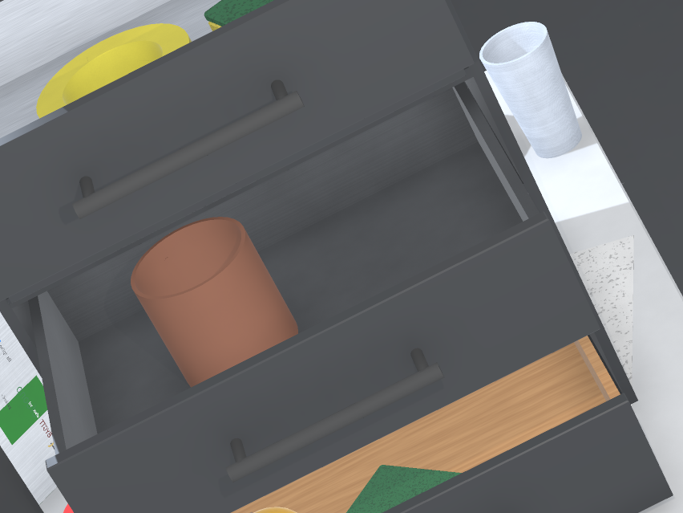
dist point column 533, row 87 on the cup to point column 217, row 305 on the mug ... 0.59 m
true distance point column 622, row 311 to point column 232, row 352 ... 0.43 m
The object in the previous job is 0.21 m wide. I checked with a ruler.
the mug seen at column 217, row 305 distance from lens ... 1.75 m
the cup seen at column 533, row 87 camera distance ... 2.25 m
